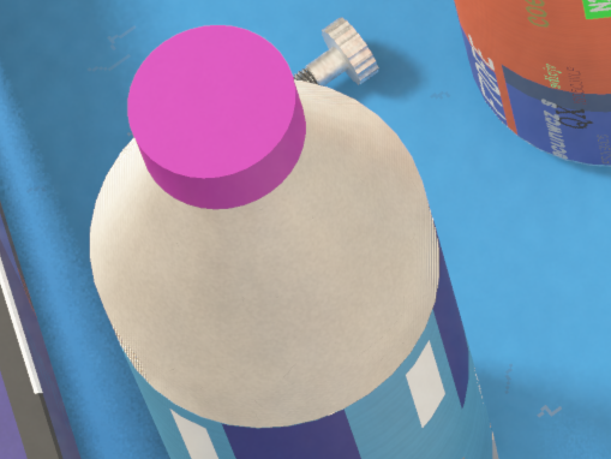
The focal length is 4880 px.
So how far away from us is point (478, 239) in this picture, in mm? Close to 1041 millimetres.
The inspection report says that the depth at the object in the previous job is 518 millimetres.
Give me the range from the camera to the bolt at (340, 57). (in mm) Approximately 1053 millimetres.
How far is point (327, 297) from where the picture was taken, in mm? It's about 886 millimetres away.
